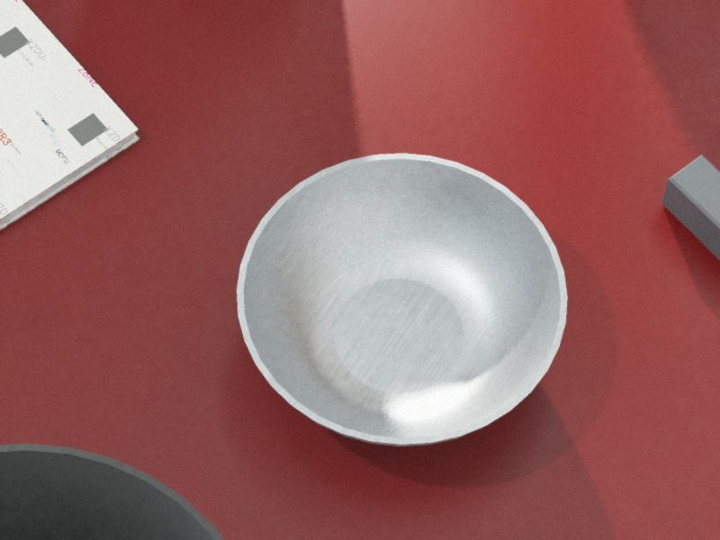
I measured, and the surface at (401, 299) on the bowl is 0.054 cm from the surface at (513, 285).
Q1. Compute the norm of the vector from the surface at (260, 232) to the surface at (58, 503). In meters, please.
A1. Straight line: 0.166 metres.

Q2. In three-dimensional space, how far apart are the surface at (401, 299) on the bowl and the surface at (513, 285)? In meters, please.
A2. That 0.054 cm doesn't fit this picture. I'd estimate 0.054 metres.

